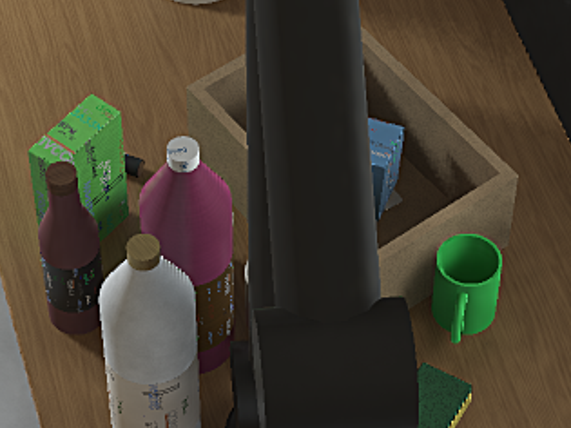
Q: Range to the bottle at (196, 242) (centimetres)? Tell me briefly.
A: Roughly 208 cm.
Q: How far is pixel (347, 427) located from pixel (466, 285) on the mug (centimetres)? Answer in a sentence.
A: That's roughly 75 cm.
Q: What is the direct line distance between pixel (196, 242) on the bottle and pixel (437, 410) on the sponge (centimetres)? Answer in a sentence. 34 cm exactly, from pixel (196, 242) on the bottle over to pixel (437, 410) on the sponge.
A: You said it's 34 cm.
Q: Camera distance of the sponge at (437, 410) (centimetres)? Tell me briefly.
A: 240 cm.
